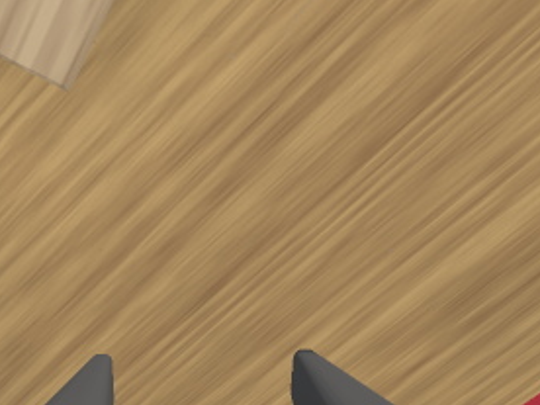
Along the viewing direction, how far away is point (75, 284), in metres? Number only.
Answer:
0.237
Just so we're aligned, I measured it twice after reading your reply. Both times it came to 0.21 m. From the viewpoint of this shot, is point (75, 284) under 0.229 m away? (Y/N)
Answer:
Y
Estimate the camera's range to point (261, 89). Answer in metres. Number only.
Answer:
0.196
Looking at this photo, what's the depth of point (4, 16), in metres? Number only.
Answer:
0.138
